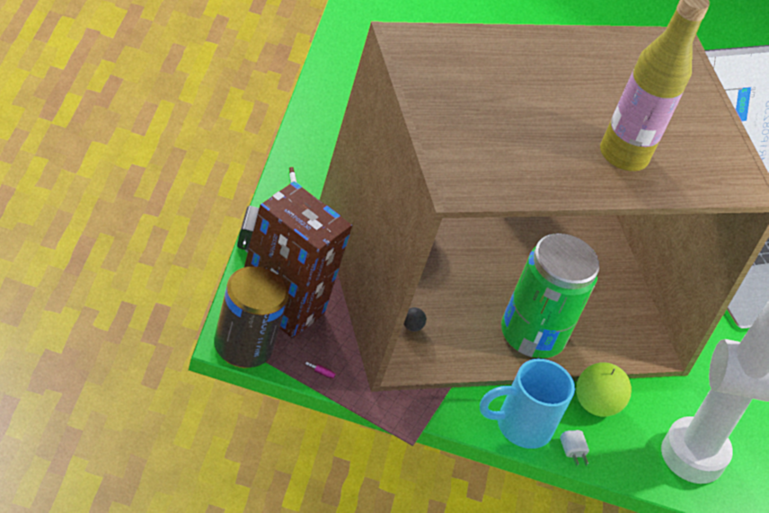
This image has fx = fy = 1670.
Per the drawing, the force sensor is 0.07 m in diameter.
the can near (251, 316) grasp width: 0.07 m.
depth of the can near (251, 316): 1.95 m.
